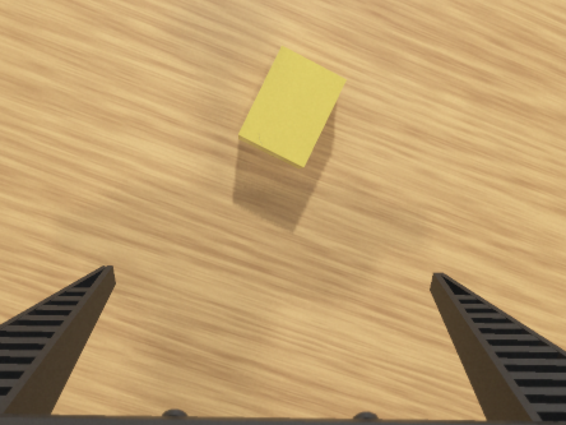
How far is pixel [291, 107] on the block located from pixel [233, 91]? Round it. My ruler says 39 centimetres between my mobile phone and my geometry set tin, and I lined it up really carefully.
3 centimetres
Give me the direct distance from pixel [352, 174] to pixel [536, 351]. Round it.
12 centimetres
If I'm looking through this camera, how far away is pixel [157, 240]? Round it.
21 centimetres
